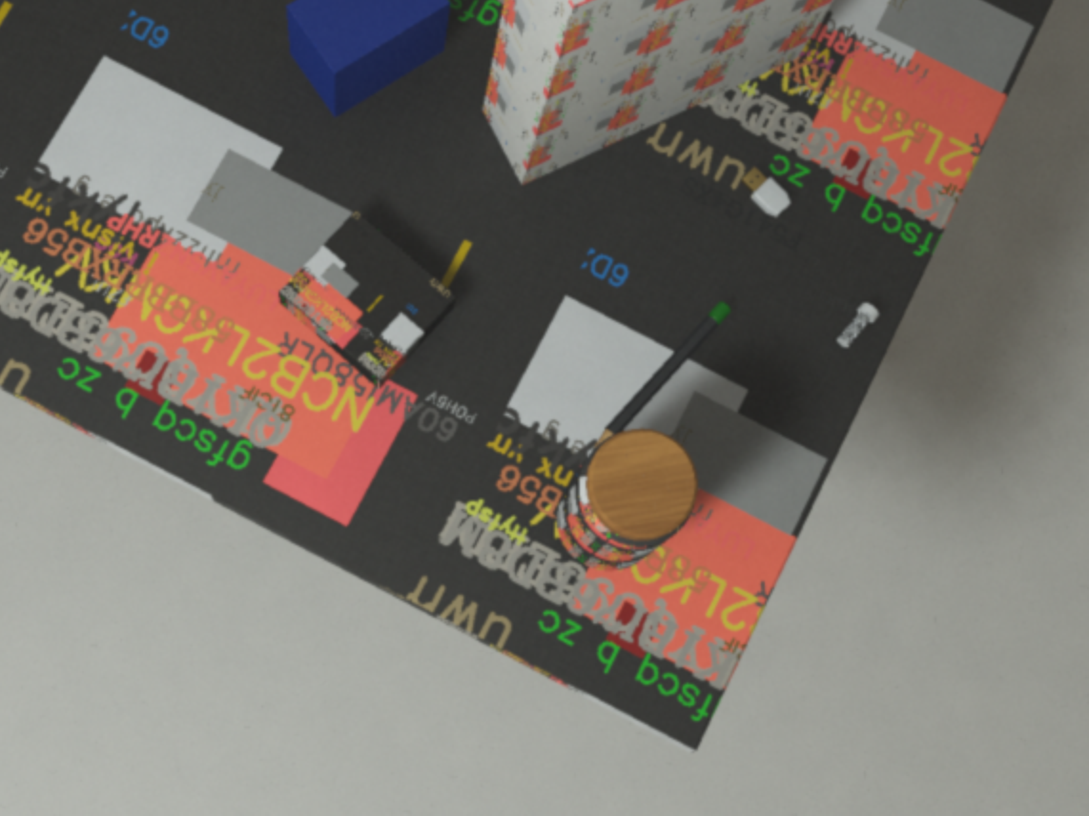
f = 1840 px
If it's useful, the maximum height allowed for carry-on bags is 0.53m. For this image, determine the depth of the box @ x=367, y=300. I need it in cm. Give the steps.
Actual size: about 8.3 cm
Edges: (316, 254), (419, 344)
Size in pixels = sqrt((419 - 316)^2 + (344 - 254)^2) = 137 px
Depth = focal length * actual size / size in pixels = 1840 * 8.3 / 137 = 111.5 cm
